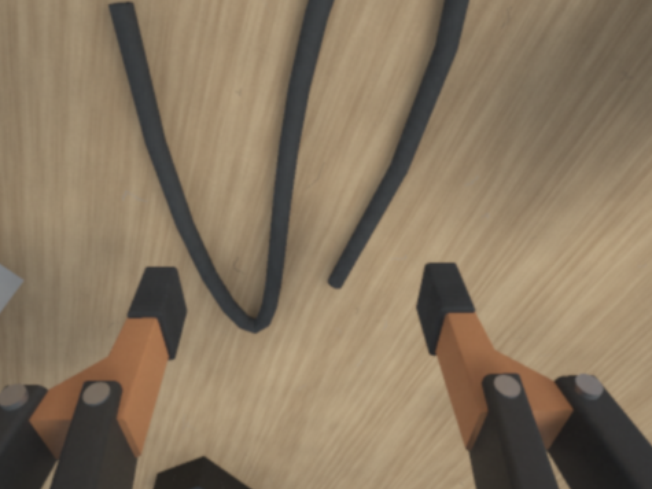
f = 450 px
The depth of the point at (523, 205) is 17.4 cm.
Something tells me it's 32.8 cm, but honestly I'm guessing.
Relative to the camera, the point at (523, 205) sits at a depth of 17.4 cm.
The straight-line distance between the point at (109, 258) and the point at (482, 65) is 15.3 cm.
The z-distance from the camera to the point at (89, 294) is 18.9 cm.
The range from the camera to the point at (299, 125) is 14.4 cm.
